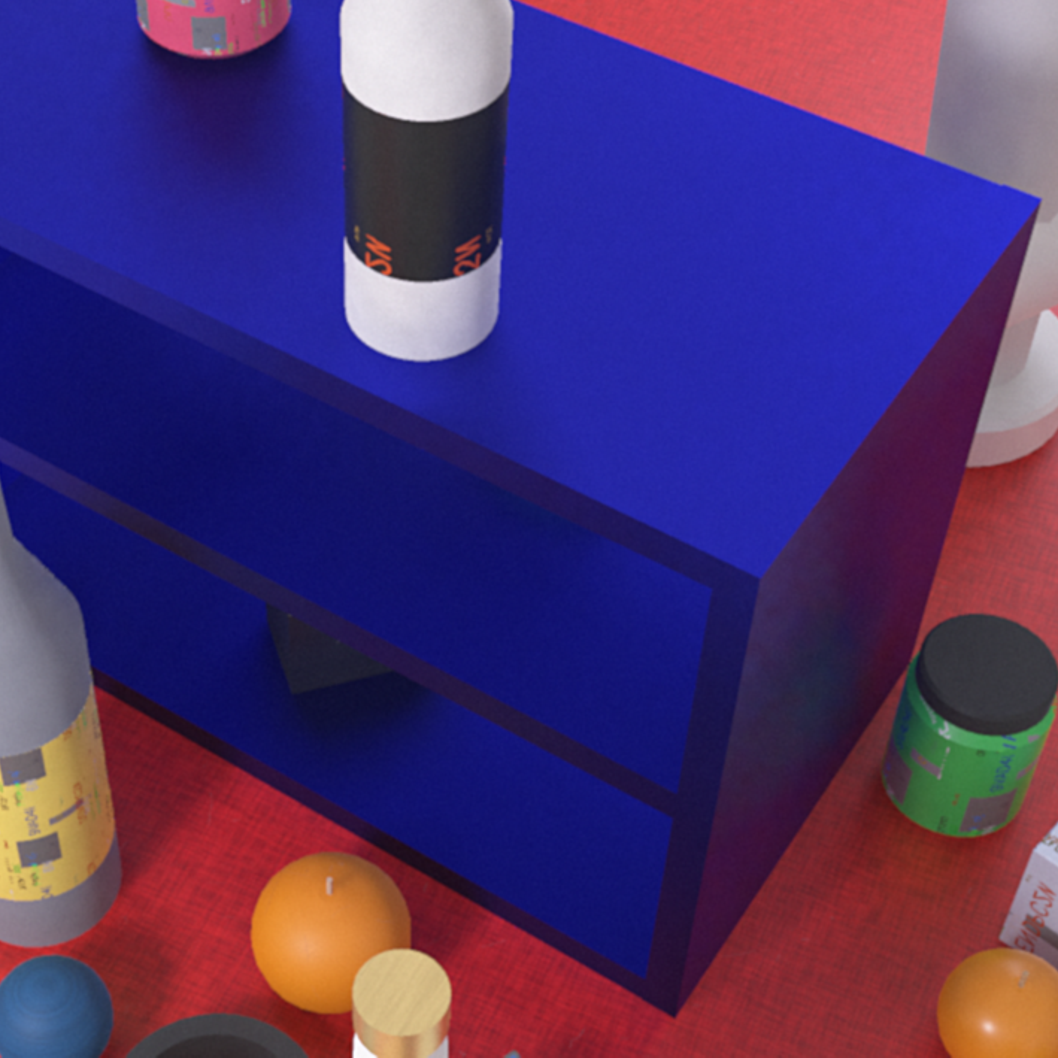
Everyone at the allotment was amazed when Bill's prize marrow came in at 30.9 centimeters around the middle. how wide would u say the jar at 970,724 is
About 6.7 centimeters
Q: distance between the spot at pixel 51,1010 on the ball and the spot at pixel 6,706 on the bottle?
About 14.6 centimeters
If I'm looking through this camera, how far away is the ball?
About 95.5 centimeters
